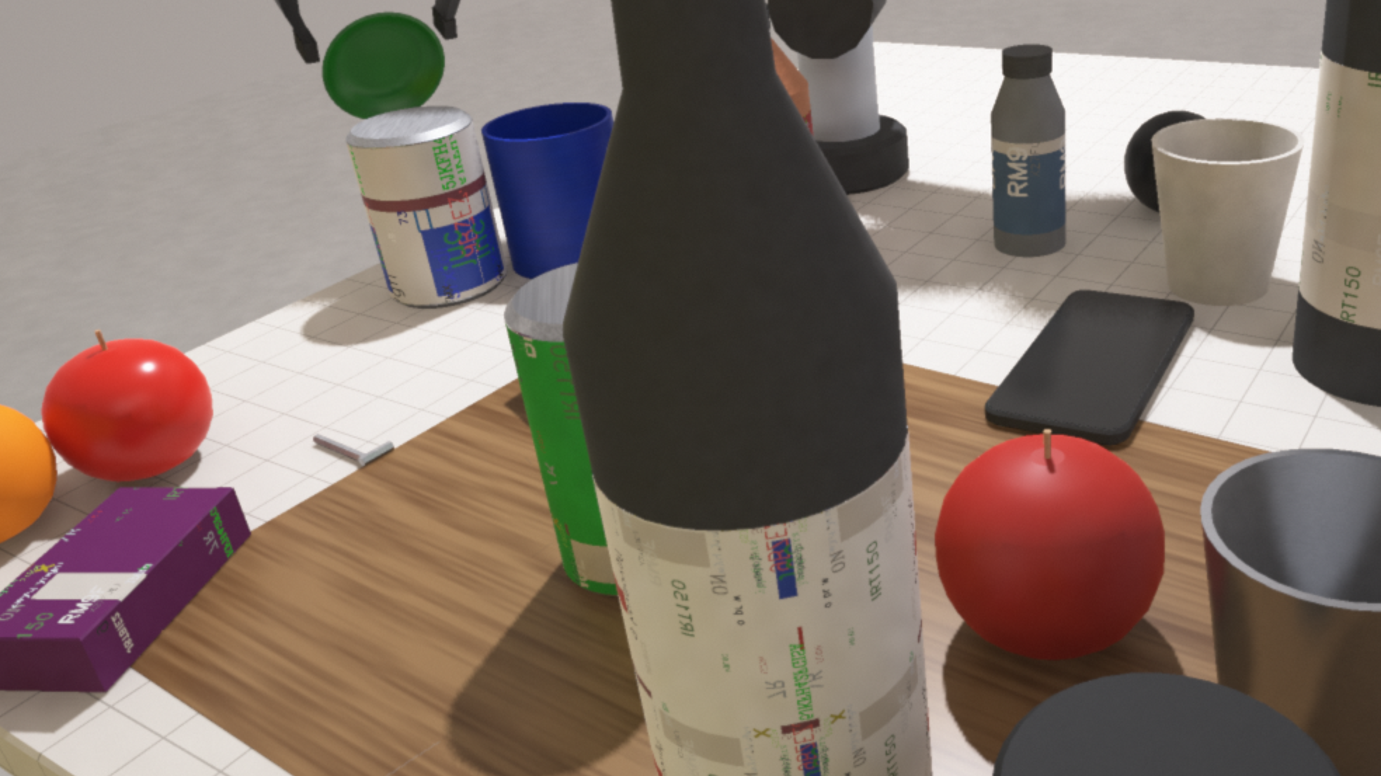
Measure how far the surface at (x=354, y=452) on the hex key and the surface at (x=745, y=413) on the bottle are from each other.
0.414 metres
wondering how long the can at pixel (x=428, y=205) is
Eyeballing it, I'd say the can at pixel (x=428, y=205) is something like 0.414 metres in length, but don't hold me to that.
0.121 metres
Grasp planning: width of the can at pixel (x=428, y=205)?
0.072 metres
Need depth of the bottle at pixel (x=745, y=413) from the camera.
0.244 metres
